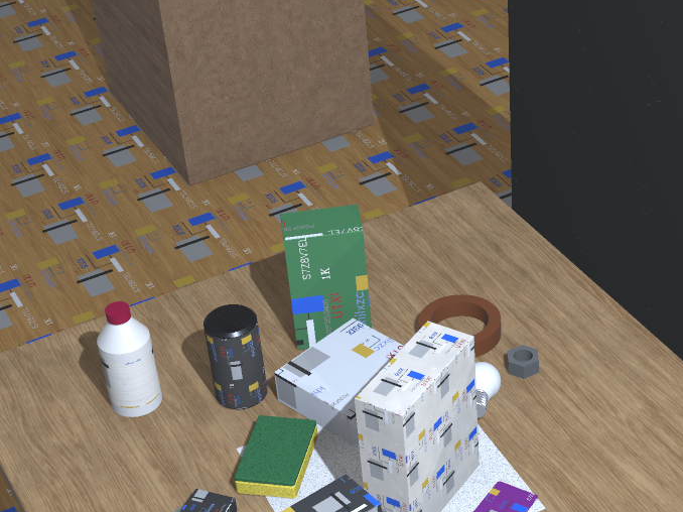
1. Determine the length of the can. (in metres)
0.13 meters
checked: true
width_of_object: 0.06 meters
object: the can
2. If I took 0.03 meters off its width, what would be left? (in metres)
0.03 meters
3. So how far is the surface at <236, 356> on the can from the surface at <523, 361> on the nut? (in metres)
0.35 meters
